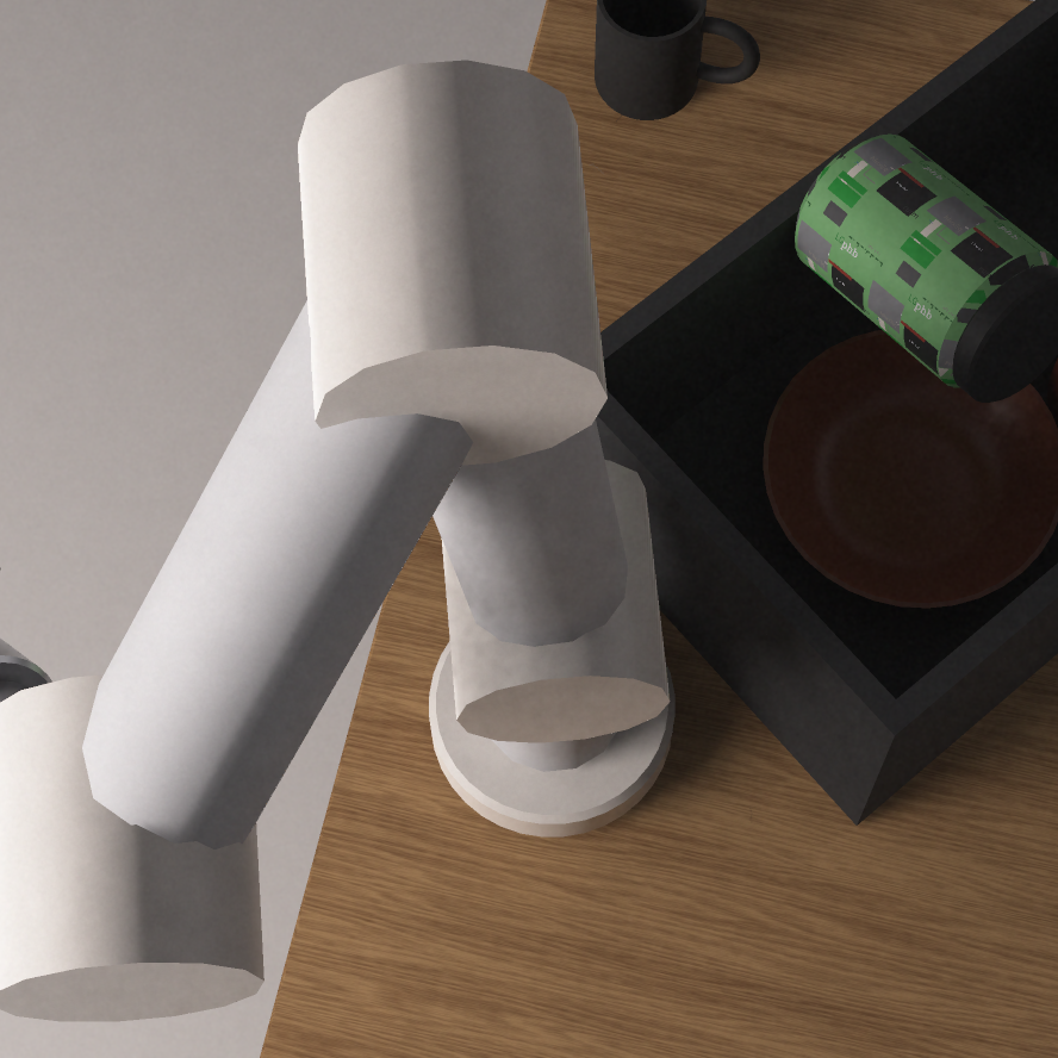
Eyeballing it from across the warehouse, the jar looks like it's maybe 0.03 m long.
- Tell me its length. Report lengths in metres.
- The longest visible dimension of the jar is 0.16 m.
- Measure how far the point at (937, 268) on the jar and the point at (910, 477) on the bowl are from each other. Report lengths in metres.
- The segment joining the point at (937, 268) on the jar and the point at (910, 477) on the bowl has a length of 0.21 m.
